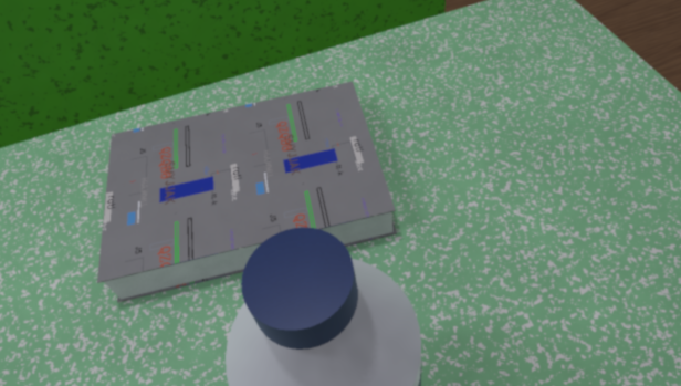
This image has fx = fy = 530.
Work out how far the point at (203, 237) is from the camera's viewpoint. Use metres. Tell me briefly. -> Depth: 0.313 m.
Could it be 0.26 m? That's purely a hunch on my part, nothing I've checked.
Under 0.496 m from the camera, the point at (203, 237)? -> yes
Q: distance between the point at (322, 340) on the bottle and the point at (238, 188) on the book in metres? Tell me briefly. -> I get 0.202 m.
